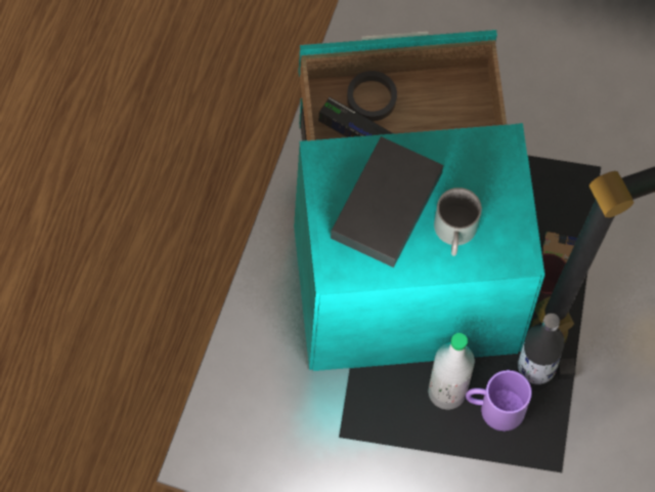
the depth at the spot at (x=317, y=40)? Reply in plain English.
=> Maybe 6.68 m.
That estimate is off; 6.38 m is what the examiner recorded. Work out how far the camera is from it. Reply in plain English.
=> That's 6.38 m.
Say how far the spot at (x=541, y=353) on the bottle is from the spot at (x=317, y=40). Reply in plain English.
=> It comes to 1.45 m.
